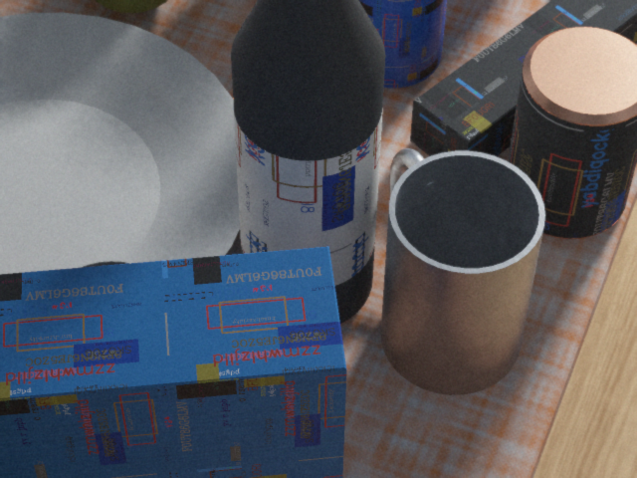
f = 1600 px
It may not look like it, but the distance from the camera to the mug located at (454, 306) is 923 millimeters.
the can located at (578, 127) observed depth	981 millimeters
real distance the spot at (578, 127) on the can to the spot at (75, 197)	345 millimeters
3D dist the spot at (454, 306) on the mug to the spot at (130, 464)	242 millimeters
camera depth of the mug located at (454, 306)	923 millimeters
